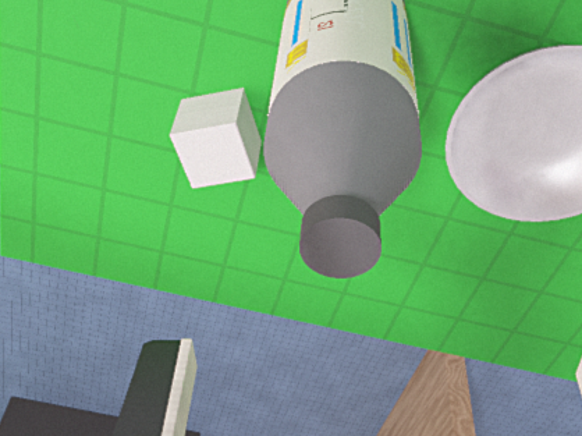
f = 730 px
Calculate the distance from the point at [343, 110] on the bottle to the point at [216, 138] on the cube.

Approx. 156 mm

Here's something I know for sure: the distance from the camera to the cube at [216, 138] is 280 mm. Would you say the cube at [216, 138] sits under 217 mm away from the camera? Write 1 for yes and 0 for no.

0

